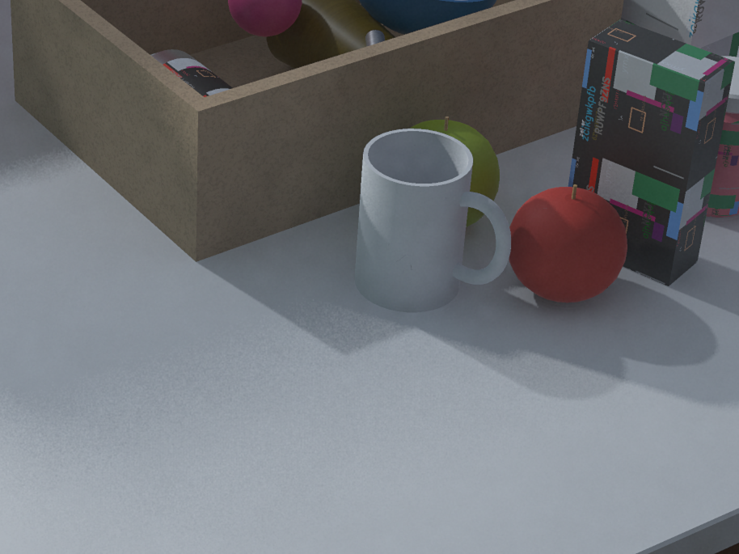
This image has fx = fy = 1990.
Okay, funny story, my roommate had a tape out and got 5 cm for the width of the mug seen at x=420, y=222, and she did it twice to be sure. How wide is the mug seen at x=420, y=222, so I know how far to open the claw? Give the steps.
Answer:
True span = 5.0 cm (from the question)
Answer: 5.0 cm
